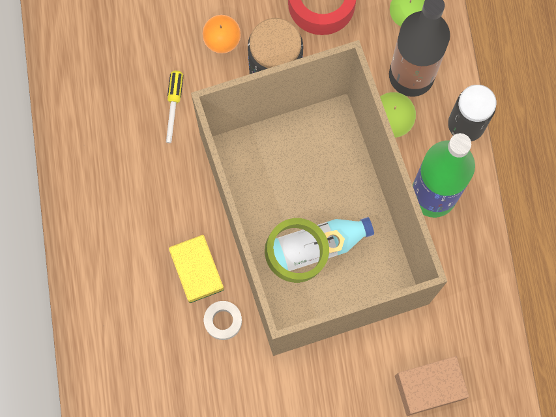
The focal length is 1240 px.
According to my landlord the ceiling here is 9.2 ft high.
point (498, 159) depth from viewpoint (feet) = 9.4
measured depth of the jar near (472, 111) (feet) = 6.3
